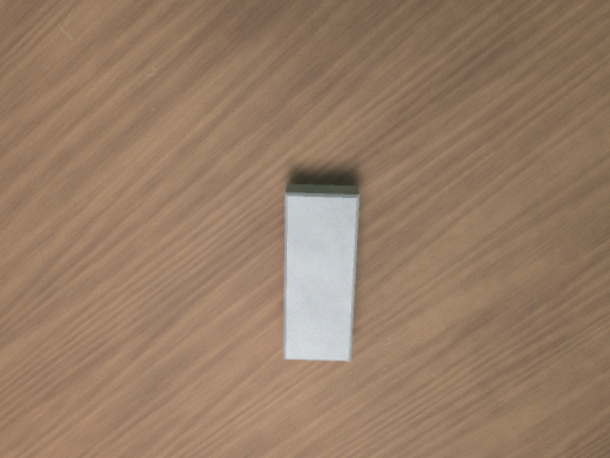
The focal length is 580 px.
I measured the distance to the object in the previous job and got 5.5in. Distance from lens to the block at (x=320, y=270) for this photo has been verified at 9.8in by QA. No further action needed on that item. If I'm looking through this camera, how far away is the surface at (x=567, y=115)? 9.6in
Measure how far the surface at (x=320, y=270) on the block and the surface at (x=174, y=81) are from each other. 4in
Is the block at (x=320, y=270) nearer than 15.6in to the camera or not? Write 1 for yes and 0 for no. 1
